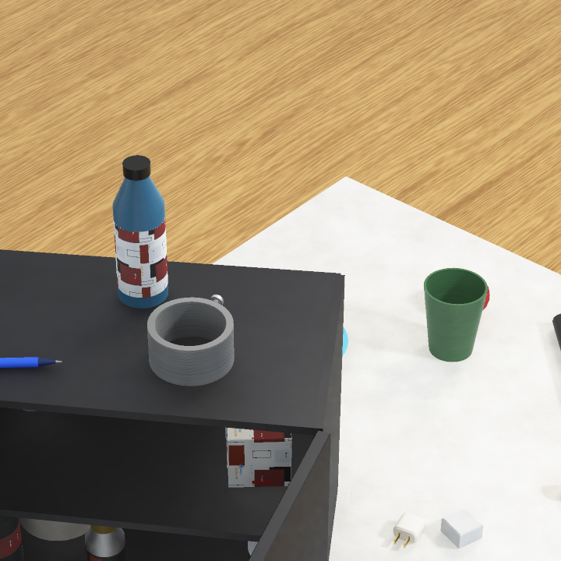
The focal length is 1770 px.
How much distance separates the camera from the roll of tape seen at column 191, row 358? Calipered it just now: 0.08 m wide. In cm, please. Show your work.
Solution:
True span = 8.0 cm (as stated)
Opposite edges: (148, 342), (233, 342)
Span in the image = 233 - 148 = 85 px
Depth = focal length × true span / span in the image = 1770 × 8.0 / 85 = 166.6 cm
